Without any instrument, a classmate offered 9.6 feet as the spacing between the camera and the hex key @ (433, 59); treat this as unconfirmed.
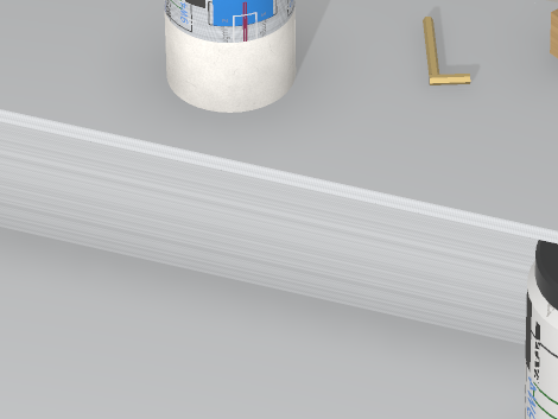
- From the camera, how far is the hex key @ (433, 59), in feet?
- Roughly 7.5 feet
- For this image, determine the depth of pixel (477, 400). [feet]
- Roughly 8 feet
